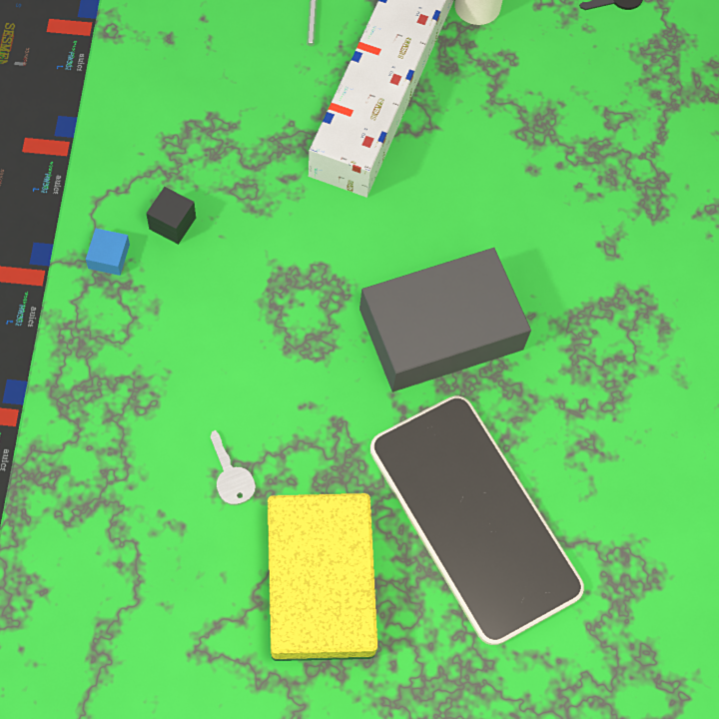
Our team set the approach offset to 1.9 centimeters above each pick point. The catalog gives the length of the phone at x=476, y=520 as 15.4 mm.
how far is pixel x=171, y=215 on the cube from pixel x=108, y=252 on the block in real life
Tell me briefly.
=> They're about 5 centimeters apart.
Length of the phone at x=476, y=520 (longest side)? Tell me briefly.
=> 15.4 mm can't be right. It looks like about 15.4 centimeters.
